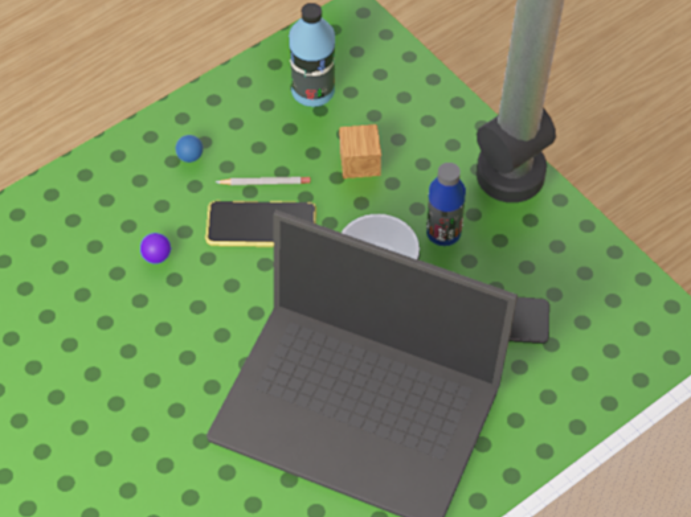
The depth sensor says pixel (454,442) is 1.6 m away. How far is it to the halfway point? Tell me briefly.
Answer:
That comes to 0.8 m.
